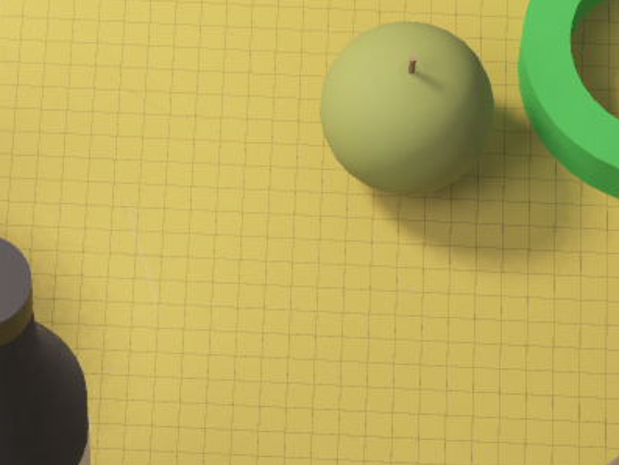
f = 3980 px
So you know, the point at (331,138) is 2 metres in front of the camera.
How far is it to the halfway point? 1 metre
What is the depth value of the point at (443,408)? 1.99 metres
